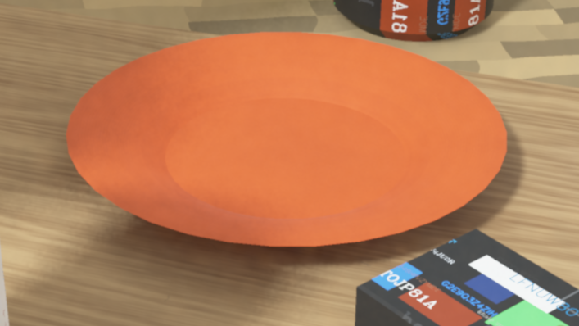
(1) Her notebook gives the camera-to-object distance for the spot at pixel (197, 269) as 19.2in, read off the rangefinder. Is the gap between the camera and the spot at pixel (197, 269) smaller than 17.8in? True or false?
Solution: False.
